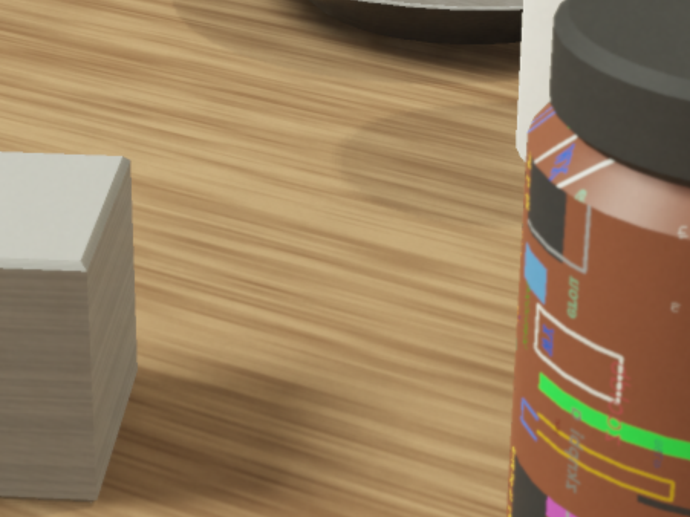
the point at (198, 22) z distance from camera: 639 mm
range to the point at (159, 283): 478 mm
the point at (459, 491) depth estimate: 399 mm
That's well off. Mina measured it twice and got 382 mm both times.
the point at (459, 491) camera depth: 382 mm
